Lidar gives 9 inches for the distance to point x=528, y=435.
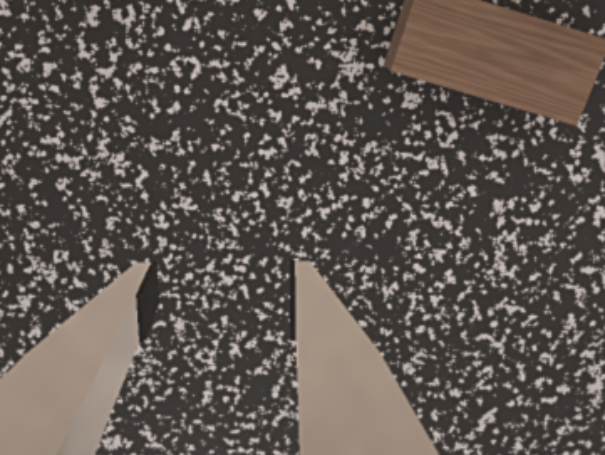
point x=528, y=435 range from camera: 9 inches
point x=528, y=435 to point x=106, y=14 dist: 7 inches
